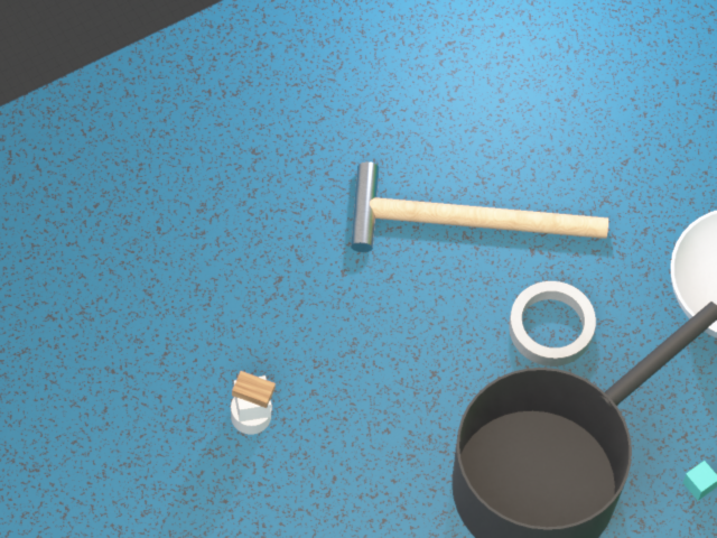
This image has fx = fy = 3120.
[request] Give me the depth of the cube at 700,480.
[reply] 3.64 meters
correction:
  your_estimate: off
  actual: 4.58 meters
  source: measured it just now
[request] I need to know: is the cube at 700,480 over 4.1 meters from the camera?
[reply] yep
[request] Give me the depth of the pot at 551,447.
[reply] 4.62 meters
